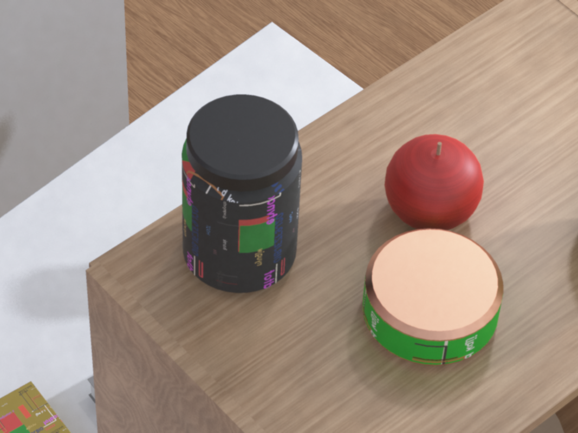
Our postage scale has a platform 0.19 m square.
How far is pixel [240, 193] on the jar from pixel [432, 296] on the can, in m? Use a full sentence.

From pixel [240, 193] on the jar to pixel [432, 296] on the can it is 0.14 m.

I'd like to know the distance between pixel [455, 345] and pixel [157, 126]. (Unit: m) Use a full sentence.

A straight line from pixel [455, 345] to pixel [157, 126] would be 0.84 m long.

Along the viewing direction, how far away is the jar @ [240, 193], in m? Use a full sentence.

The depth of the jar @ [240, 193] is 1.2 m.

